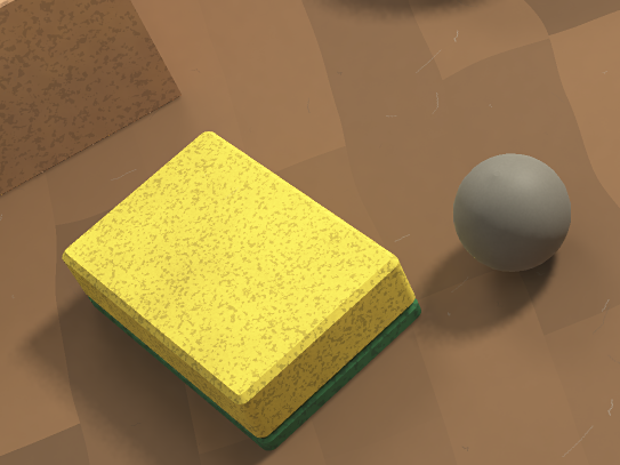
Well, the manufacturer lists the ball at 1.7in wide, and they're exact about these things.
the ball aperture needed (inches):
1.7
